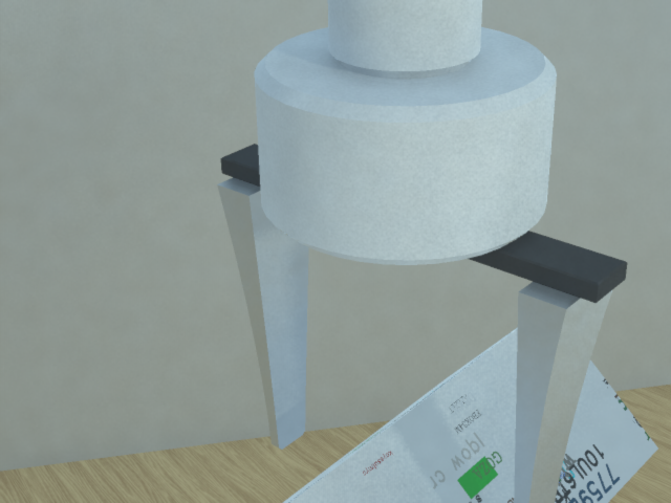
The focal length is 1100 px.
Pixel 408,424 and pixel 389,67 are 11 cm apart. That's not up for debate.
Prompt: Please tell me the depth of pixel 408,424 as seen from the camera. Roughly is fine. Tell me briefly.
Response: The depth is 30 cm.

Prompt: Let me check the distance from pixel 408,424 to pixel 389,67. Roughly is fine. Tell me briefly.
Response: It's 11 cm.

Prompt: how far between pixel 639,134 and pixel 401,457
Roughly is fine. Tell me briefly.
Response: It comes to 257 cm.

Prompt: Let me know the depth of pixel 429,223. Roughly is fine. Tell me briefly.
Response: The camera is 23 cm from pixel 429,223.

